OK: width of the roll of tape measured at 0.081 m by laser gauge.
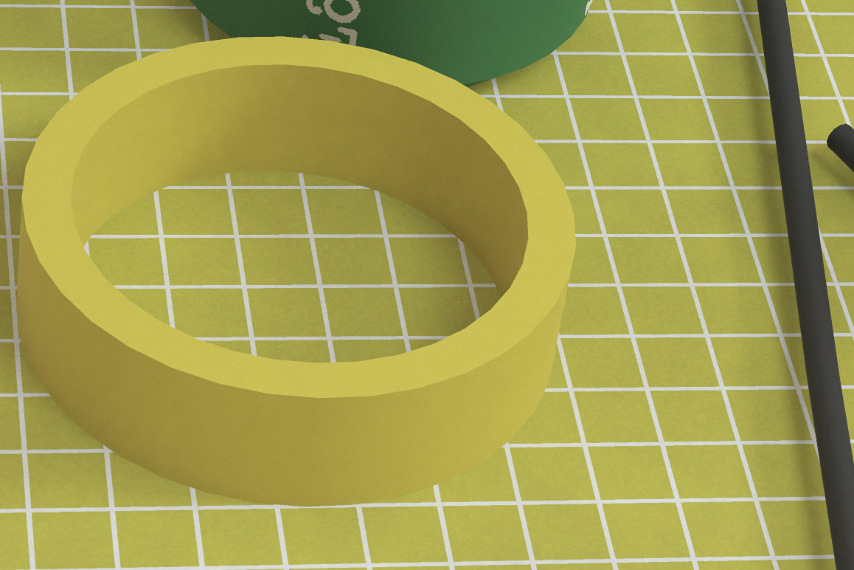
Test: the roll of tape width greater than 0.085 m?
No.

